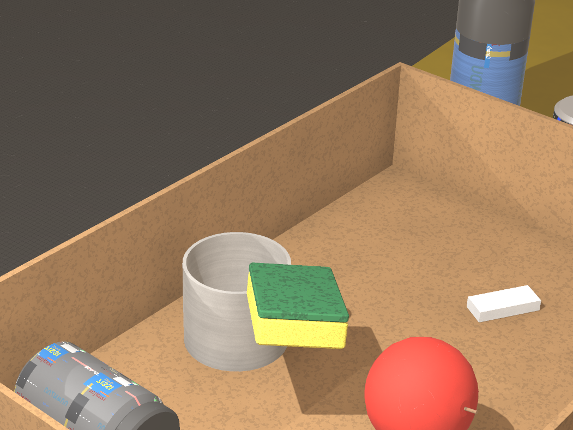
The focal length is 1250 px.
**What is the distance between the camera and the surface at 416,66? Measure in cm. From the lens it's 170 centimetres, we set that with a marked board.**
170 centimetres

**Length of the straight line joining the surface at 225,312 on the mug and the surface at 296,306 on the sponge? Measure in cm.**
about 12.4 centimetres

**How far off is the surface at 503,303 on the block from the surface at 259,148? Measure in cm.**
about 28.4 centimetres

